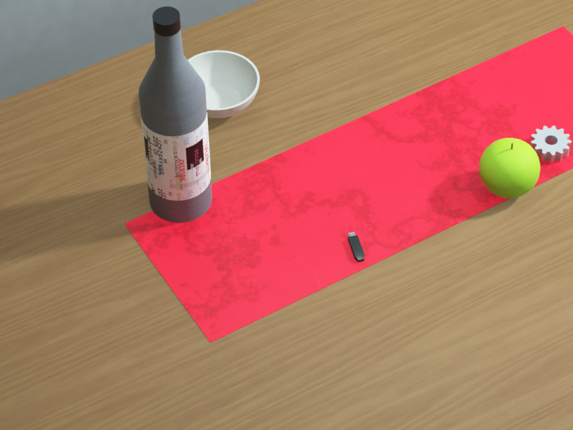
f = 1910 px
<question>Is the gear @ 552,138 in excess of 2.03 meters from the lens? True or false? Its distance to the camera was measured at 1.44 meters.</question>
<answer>False</answer>
